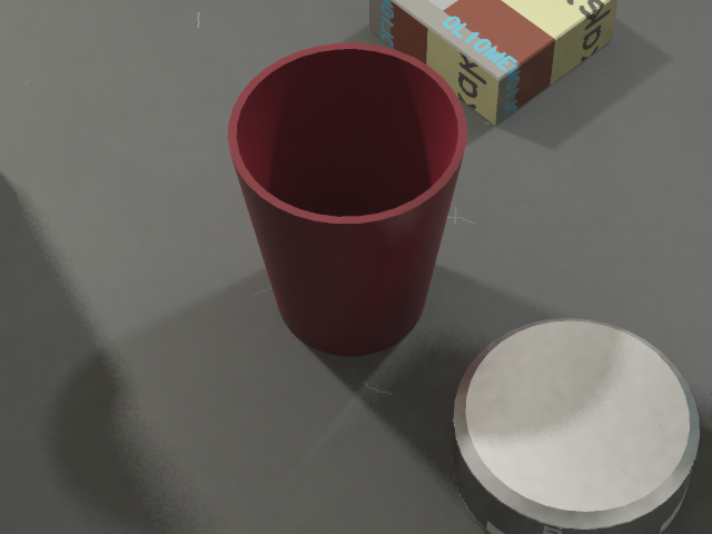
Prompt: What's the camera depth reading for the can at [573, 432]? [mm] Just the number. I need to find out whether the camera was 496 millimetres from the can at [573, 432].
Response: 589

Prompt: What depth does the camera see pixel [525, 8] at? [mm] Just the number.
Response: 719

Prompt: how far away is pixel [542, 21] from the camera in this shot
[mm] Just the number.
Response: 715

